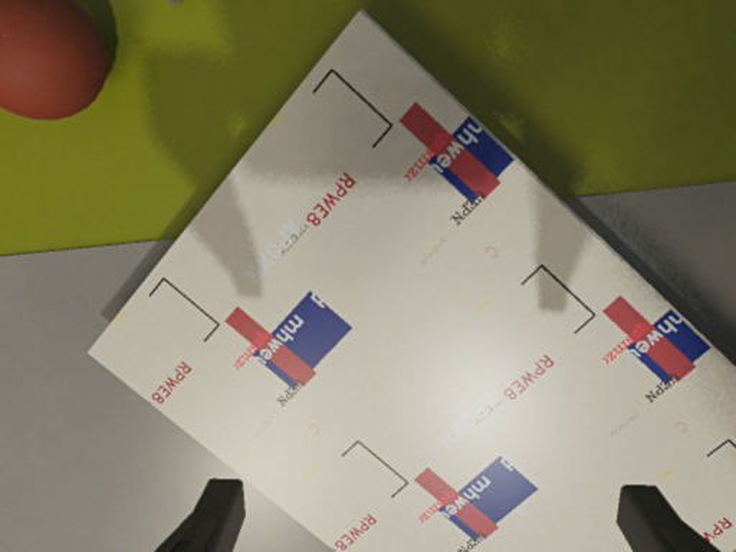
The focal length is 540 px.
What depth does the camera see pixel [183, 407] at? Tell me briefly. I'd estimate 0.197 metres.
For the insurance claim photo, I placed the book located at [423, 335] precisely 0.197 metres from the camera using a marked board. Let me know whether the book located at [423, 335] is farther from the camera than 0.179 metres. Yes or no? Yes
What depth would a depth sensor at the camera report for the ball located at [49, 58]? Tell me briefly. It's 0.165 metres away.
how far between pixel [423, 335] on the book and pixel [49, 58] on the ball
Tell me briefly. Straight line: 0.15 metres.
